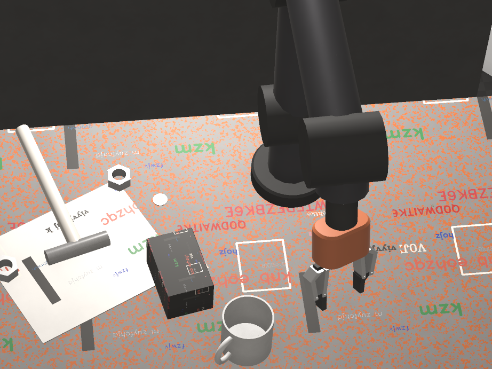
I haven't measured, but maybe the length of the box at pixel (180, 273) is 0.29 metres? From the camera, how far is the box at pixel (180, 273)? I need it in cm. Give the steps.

Real size ≈ 13.9 cm
Opposite edges: (165, 234), (194, 312)
Size in pixels = √((194 − 165)² + (312 − 234)²) = 83 px
Focal length ≈ 1960 px
Depth = focal length × real size ÷ size in pixels = 1960 × 13.9 ÷ 83 = 328.2 cm
